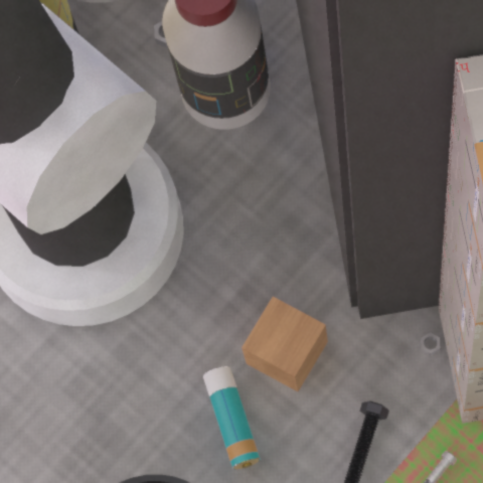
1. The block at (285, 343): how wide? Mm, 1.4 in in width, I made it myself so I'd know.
1.4 in, as you mentioned.
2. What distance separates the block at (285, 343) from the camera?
That's 36.7 in.
